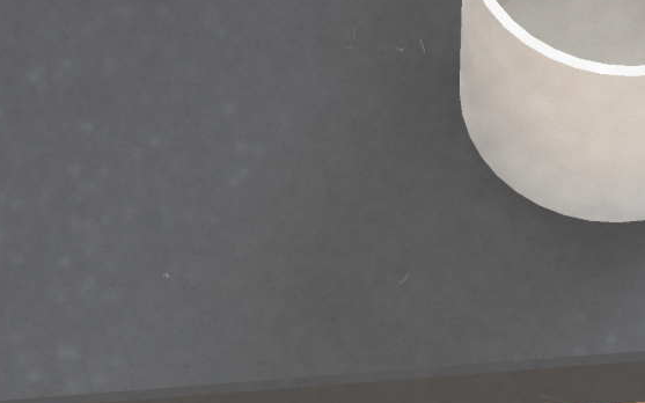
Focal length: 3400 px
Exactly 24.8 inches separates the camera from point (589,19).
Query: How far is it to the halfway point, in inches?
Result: 12.4 inches
